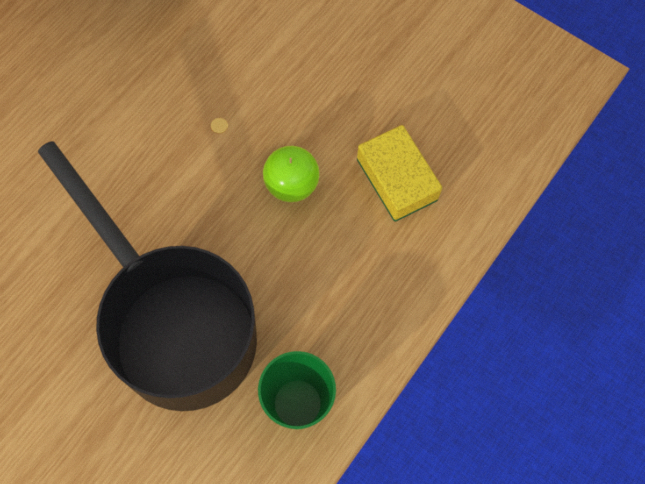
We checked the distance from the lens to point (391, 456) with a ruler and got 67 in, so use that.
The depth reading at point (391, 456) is 67 in.
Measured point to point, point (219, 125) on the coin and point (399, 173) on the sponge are 10 in apart.
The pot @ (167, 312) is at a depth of 39 in.
